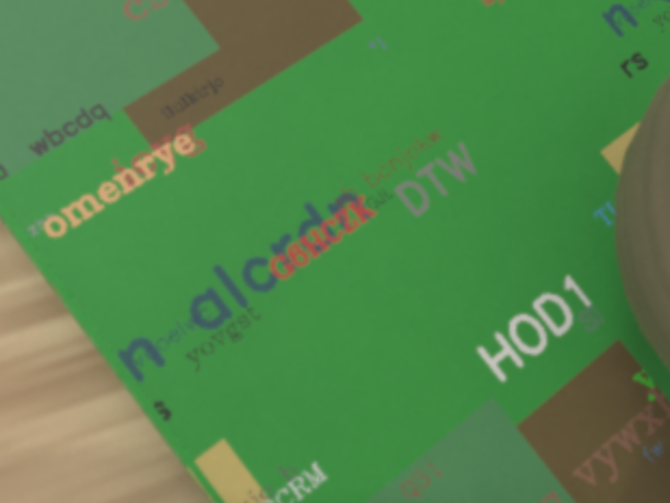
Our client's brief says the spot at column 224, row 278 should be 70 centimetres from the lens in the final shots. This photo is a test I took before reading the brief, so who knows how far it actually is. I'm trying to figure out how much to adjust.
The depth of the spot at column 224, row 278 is 12.6 centimetres.
